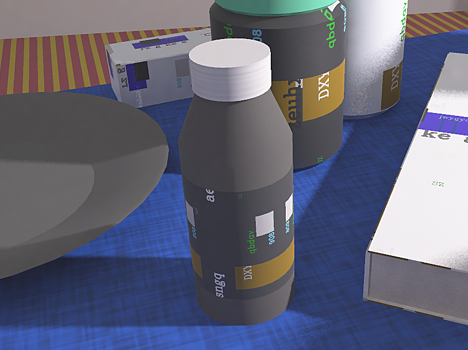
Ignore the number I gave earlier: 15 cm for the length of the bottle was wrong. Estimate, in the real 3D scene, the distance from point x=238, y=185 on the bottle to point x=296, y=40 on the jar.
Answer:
About 12.3 cm.
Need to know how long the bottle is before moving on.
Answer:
About 12.1 cm.
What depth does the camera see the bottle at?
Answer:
About 23.7 cm.
